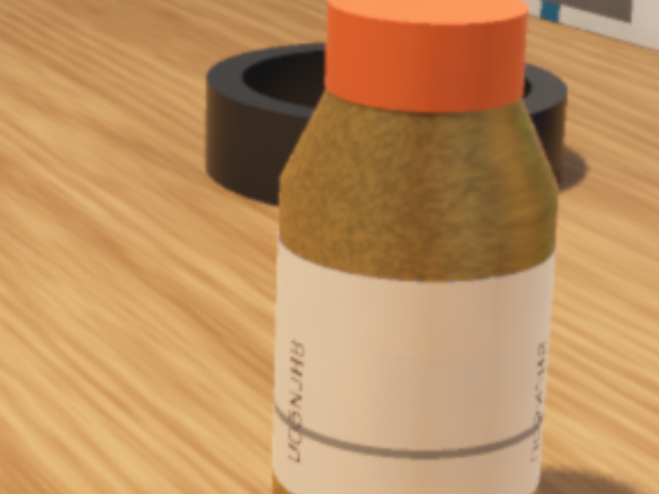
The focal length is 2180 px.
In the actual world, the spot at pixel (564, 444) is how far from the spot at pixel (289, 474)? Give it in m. ~0.079m
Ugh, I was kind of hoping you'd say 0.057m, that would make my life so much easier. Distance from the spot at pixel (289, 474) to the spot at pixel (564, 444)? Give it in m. That's roughly 0.079m.
